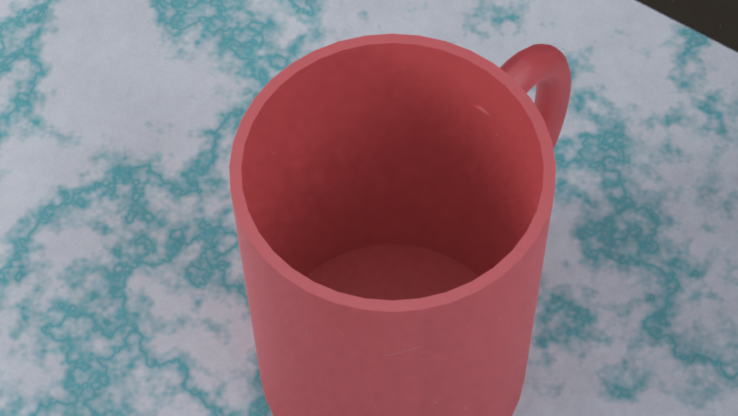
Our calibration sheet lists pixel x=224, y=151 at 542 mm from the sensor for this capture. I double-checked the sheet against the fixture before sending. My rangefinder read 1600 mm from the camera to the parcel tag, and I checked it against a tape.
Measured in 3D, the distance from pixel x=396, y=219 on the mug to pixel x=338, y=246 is 20 mm.
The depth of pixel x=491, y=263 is 499 mm.
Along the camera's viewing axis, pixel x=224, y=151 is 542 mm out.
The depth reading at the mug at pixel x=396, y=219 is 506 mm.
